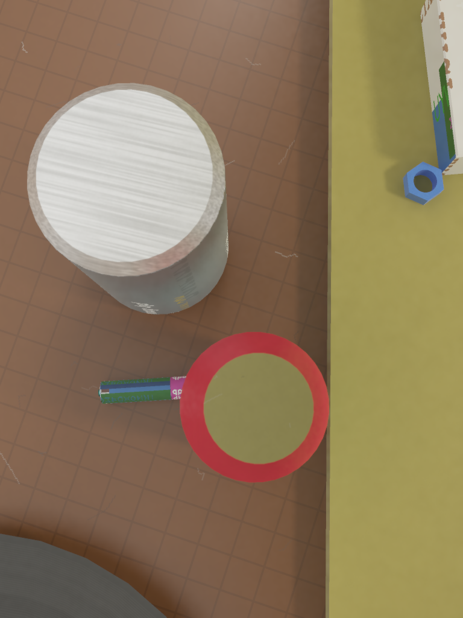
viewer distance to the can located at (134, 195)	25 cm
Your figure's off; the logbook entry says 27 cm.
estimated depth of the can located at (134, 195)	27 cm
